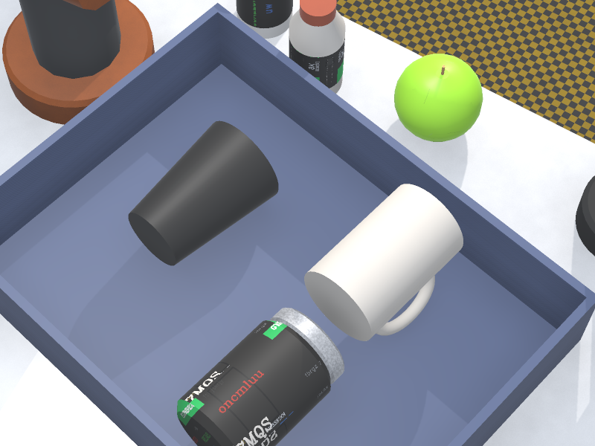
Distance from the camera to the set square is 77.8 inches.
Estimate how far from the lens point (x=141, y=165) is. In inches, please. 43.5 inches
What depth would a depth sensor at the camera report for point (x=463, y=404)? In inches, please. 39.4 inches
